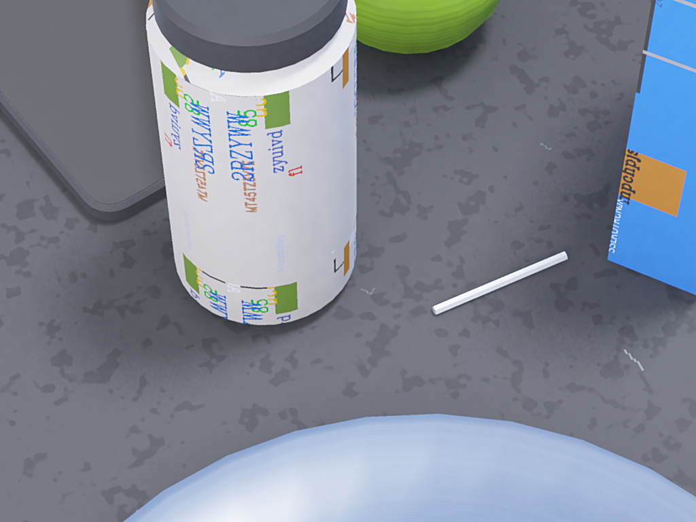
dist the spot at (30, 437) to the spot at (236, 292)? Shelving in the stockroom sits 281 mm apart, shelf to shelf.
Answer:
Approximately 79 mm.
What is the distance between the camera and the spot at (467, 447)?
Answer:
Approximately 620 mm.
